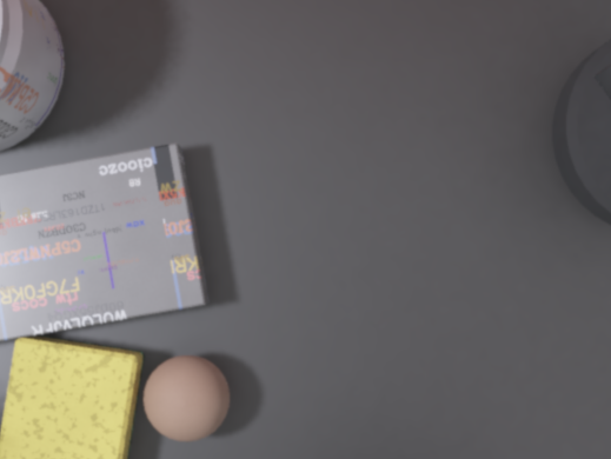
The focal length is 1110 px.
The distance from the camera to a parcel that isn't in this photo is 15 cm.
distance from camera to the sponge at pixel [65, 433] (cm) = 50.3
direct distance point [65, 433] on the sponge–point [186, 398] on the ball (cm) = 6
